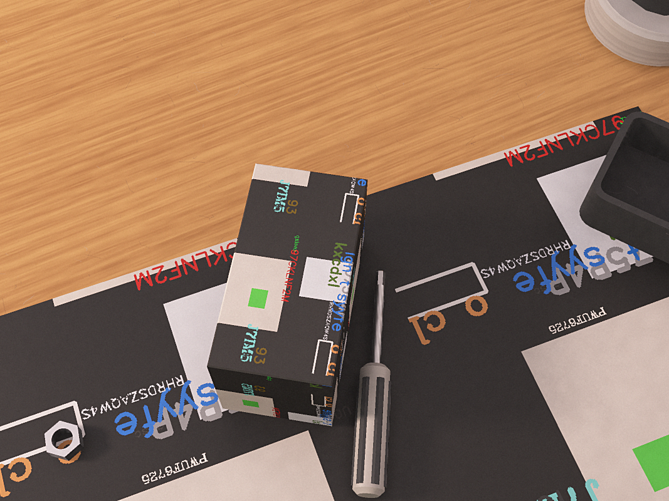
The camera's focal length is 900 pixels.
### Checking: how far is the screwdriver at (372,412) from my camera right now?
~20.7 in.

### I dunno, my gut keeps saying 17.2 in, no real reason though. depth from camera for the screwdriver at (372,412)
~20.7 in.

